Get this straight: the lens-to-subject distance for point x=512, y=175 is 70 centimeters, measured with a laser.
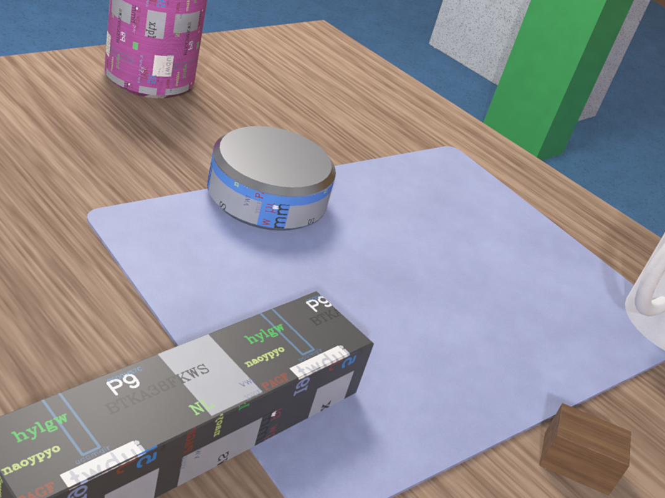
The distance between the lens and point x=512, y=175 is 70 centimeters.
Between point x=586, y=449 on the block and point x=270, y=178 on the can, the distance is 25 centimeters.
